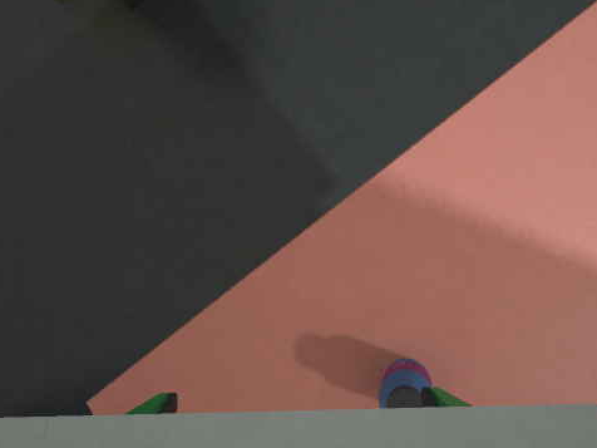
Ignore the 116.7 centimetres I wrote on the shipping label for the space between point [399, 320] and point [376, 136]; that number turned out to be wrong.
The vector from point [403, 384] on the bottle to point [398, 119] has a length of 102.9 centimetres.
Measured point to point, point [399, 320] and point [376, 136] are 92.1 centimetres apart.
